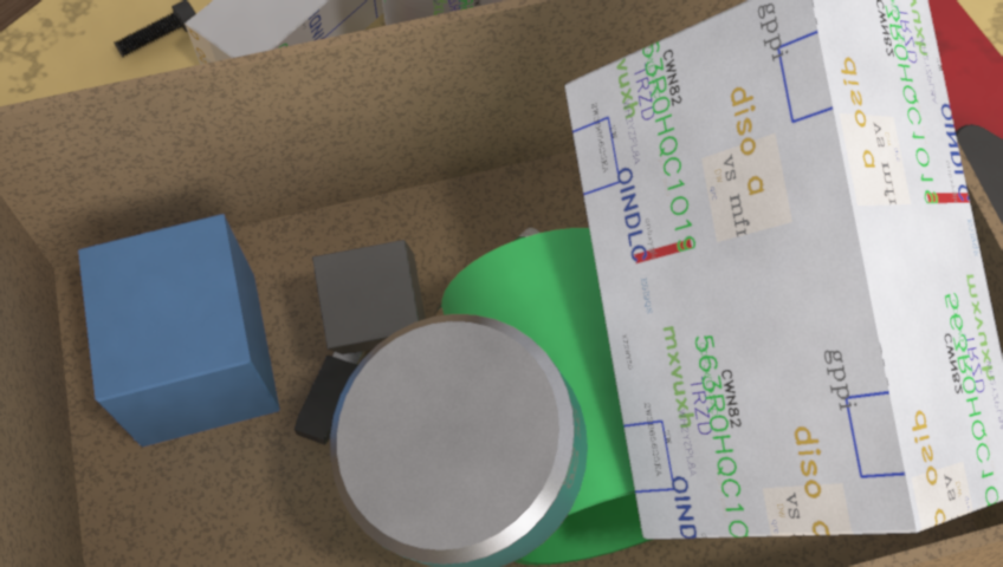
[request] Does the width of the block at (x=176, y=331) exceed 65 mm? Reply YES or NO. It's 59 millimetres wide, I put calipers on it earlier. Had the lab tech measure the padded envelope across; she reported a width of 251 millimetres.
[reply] NO
